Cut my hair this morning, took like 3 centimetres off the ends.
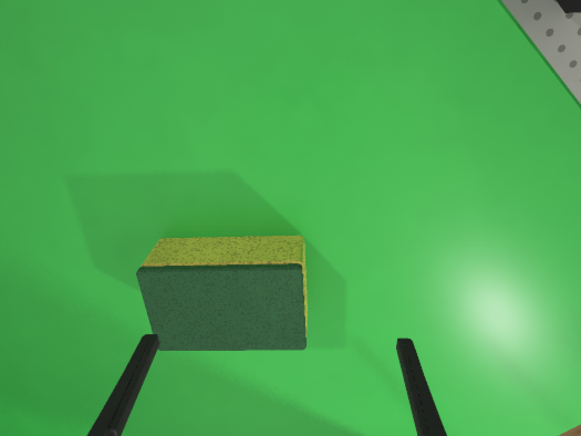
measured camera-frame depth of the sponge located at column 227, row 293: 24 centimetres.
